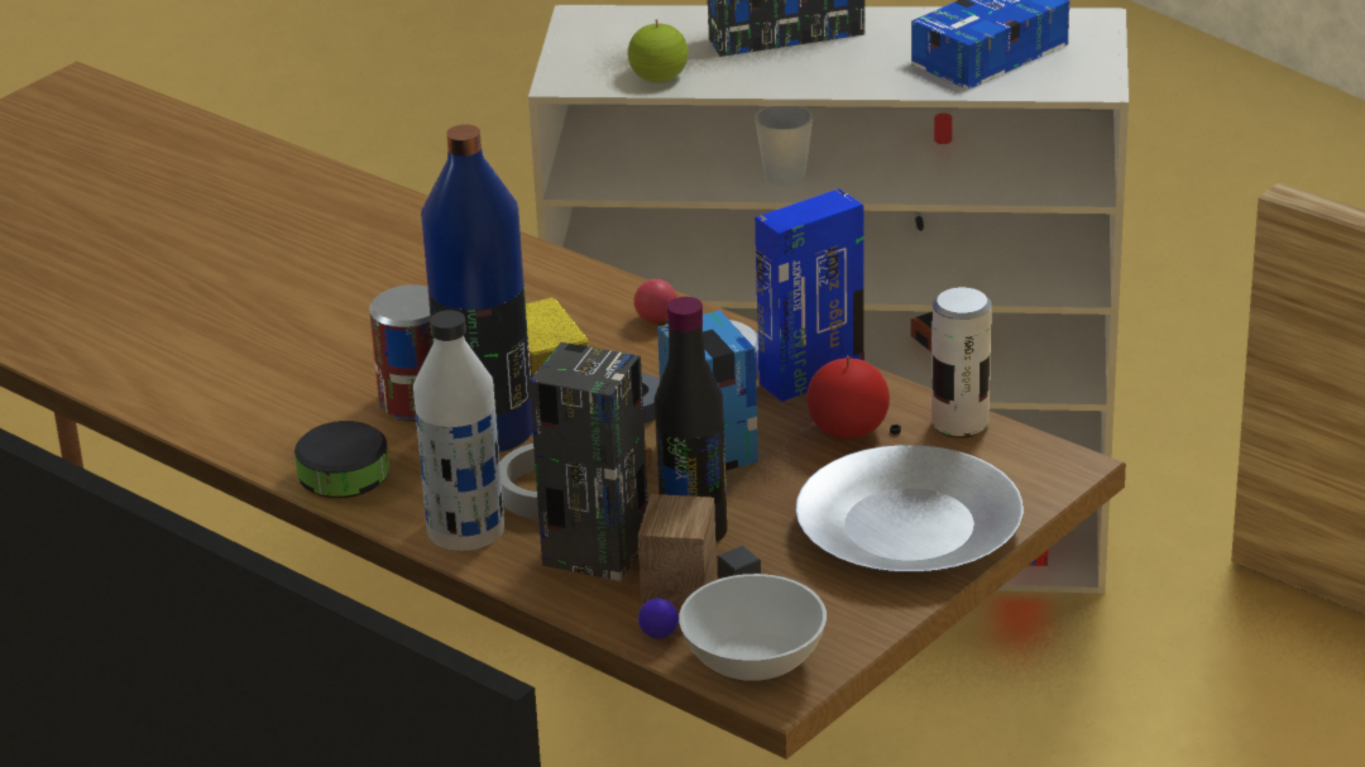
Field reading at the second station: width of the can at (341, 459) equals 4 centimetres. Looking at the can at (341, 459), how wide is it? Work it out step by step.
Actual span: about 4.0 cm (given)
There's nothing to calculate: the width is 4.0 cm.
